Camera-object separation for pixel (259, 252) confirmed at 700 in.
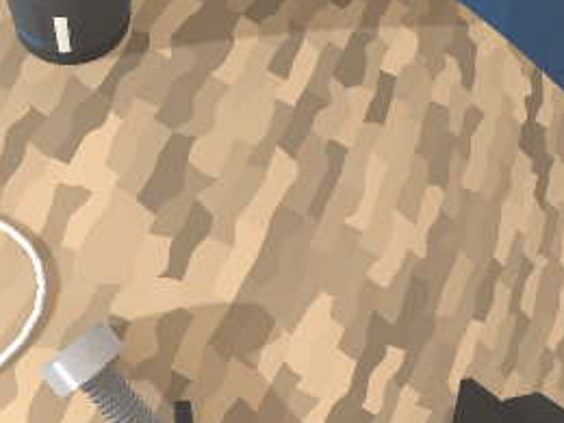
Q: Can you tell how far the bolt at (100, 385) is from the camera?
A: 7.8 in
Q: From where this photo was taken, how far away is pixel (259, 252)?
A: 700 in can't be right. It looks like about 10.4 in.
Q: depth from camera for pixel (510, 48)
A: 14.4 in
